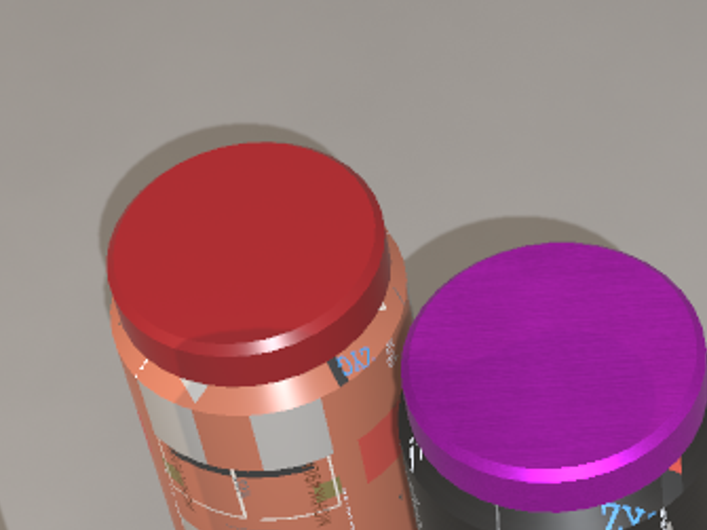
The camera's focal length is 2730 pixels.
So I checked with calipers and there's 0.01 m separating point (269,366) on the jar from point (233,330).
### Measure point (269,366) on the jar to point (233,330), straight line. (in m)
0.01

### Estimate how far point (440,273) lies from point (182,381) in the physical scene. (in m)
0.12

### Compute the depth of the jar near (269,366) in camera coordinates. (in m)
0.54

